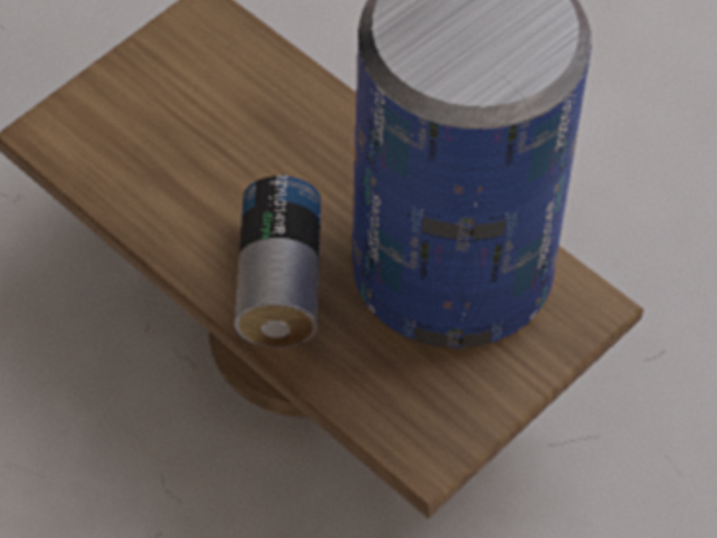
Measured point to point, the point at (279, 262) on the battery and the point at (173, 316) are 0.11 m apart.
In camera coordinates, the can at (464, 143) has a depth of 0.58 m.
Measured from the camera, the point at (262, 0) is 0.86 m away.
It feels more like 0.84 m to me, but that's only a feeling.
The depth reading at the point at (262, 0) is 0.86 m.
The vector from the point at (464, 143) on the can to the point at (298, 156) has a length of 0.14 m.
